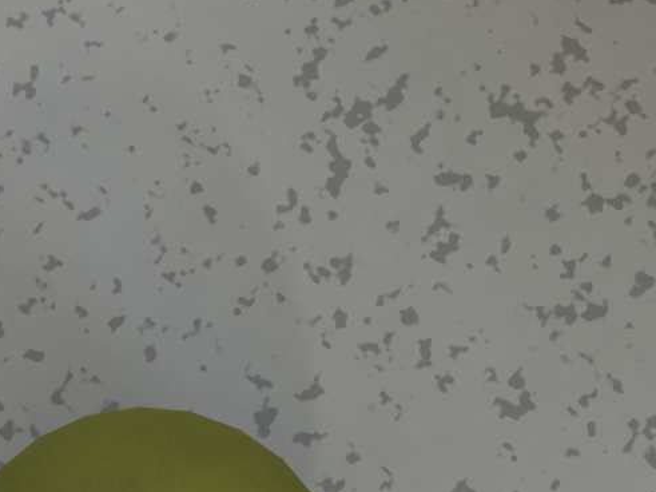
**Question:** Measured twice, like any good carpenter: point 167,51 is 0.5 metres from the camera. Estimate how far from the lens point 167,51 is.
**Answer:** 0.5 metres.

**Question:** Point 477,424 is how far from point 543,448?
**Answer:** 0.012 metres.

